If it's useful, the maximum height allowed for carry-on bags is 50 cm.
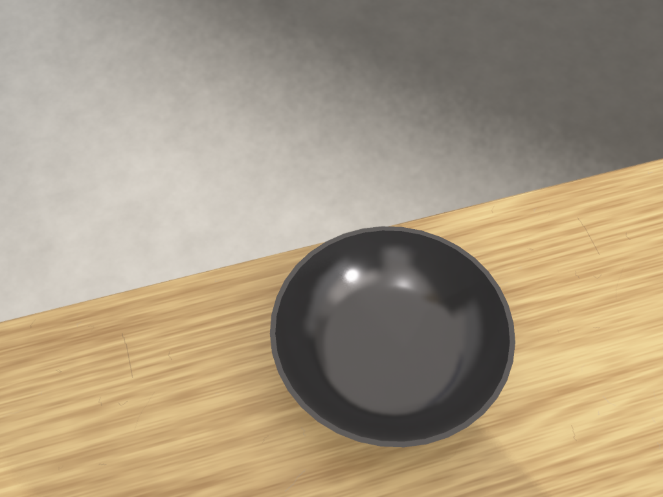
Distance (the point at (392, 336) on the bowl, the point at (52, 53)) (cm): 162
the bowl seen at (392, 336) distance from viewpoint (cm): 51
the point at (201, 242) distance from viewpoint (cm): 165
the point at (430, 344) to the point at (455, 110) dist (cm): 138
